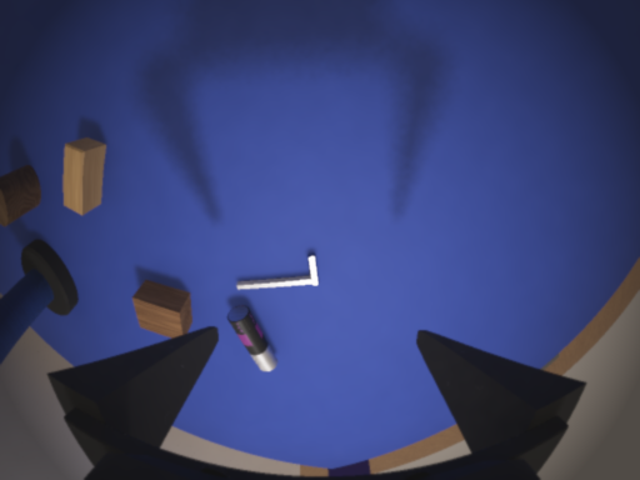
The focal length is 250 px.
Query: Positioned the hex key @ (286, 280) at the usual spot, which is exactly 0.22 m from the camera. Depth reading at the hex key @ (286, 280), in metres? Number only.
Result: 0.22
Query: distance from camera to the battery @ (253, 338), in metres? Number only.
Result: 0.233
